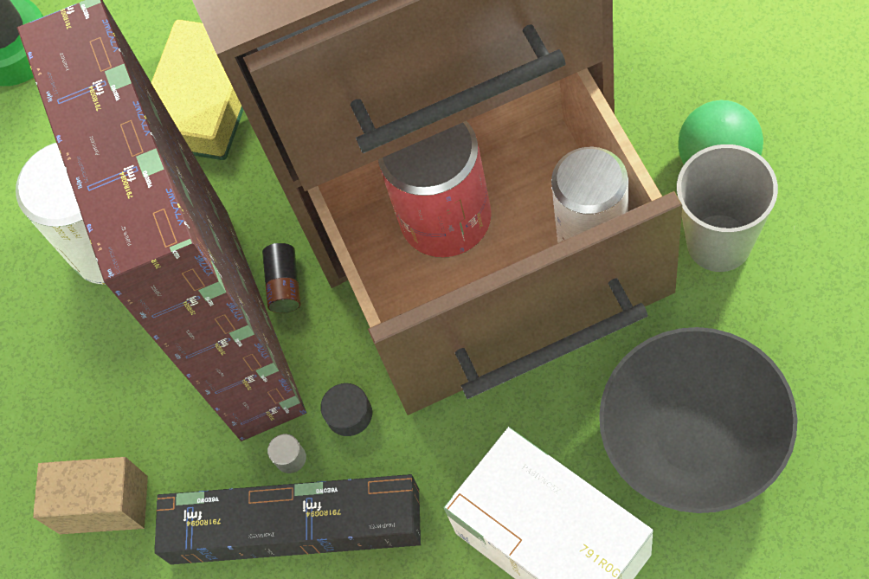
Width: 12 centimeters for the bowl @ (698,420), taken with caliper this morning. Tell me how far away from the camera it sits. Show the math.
True span ~ 12.0 cm (your figure)
Edges: (600, 420), (796, 420)
Span in the image = 796 - 600 = 196 px
Focal length ~ 1320 px
Depth = focal length * true span / span in the image = 1320 * 12.0 / 196 = 80.8 cm
